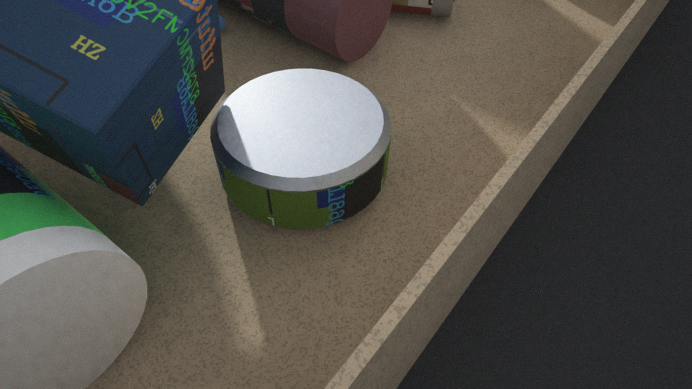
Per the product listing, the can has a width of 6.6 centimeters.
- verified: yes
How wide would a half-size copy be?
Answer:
3.3 centimeters.
